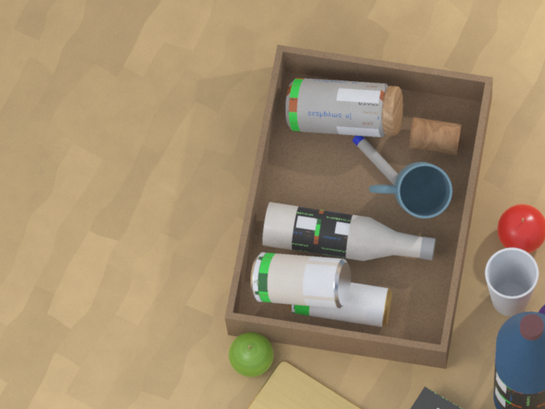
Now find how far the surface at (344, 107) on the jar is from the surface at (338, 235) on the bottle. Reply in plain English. ~18cm
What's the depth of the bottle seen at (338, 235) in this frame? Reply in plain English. 458cm.
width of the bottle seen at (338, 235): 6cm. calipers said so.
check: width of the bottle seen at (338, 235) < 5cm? No
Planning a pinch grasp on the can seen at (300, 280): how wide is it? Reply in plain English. 7cm wide.
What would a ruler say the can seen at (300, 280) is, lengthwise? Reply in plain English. 14cm.
